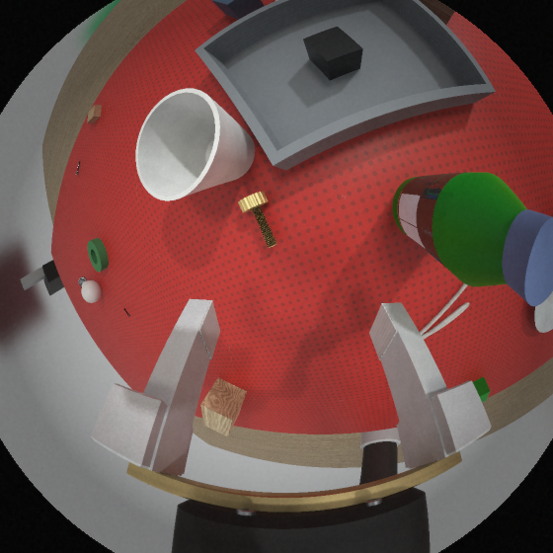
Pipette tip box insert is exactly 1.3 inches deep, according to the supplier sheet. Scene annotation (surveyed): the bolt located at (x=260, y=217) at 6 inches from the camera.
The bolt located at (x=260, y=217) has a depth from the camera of 6 inches.
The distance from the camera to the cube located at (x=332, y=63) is 3 inches.
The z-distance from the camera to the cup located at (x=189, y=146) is 5 inches.
